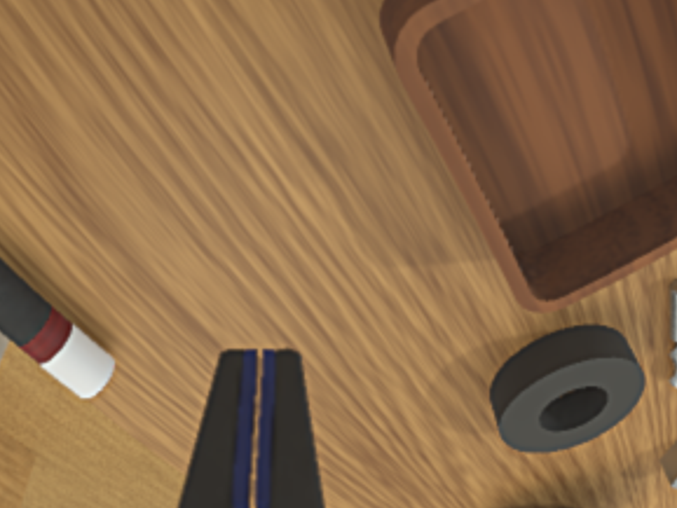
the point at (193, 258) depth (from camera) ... 0.2 meters
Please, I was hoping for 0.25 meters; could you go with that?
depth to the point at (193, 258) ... 0.2 meters
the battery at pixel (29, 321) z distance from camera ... 0.19 meters
